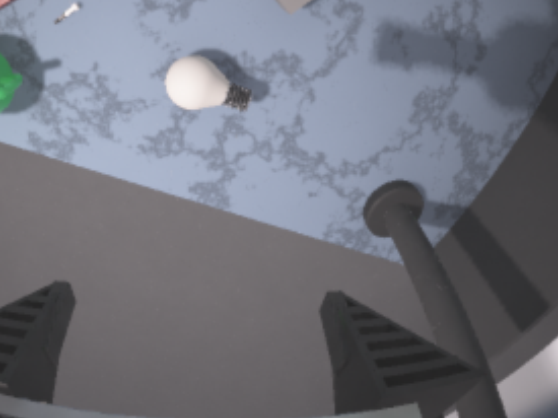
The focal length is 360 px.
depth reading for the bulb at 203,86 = 307 mm
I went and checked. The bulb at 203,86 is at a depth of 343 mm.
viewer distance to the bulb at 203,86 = 343 mm
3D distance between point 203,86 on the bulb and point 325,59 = 155 mm
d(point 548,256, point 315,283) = 1392 mm
